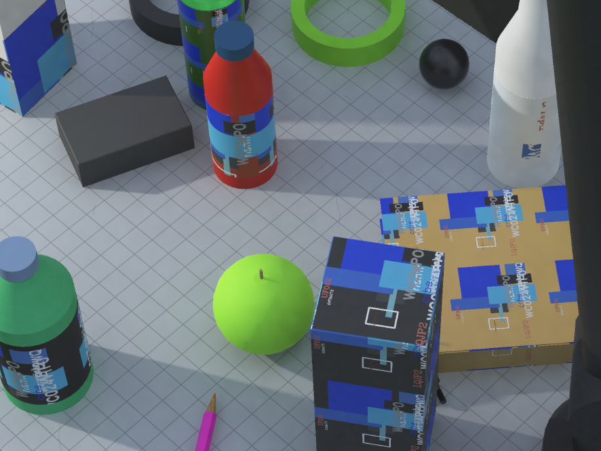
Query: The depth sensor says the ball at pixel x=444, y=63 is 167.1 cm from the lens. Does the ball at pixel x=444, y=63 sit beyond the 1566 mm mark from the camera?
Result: yep
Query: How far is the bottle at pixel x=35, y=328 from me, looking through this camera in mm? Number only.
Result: 1414
